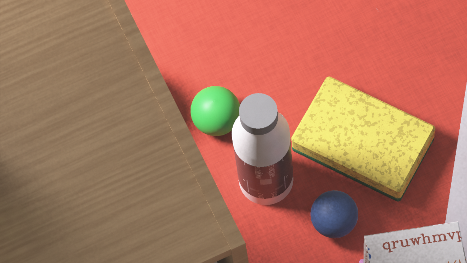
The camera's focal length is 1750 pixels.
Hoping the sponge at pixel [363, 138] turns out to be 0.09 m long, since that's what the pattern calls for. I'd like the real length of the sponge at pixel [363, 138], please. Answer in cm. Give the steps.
Distance ≈ 147.6 cm
Opposite edges: (306, 110), (419, 165)
Apparent span = √((419 - 306)² + (165 - 110)²) = 126 px
Real span = distance · apparent span / focal length = 147.6 · 126 / 1750 = 10.6 cm
